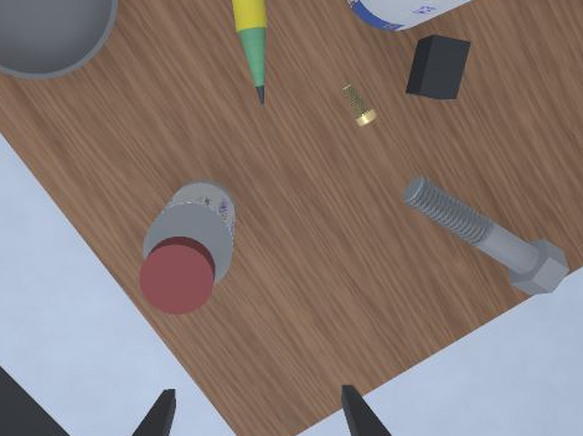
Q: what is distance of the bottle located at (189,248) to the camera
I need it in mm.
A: That's 201 mm.
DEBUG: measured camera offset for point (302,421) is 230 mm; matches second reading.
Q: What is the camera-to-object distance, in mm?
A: It's 230 mm.
